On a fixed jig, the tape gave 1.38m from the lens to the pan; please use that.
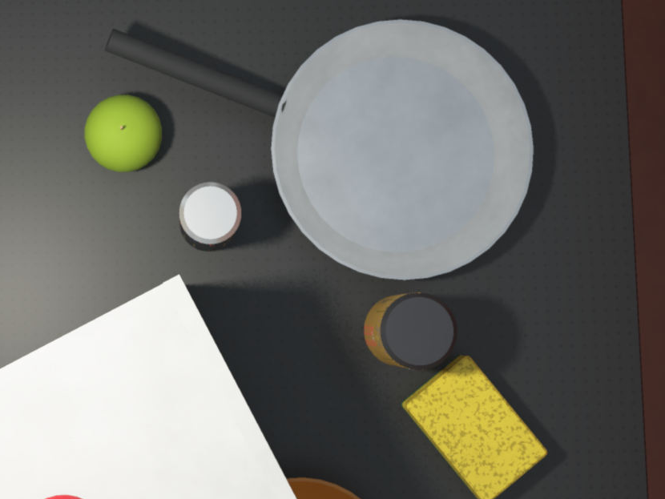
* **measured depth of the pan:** 1.38m
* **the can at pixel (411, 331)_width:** 0.06m
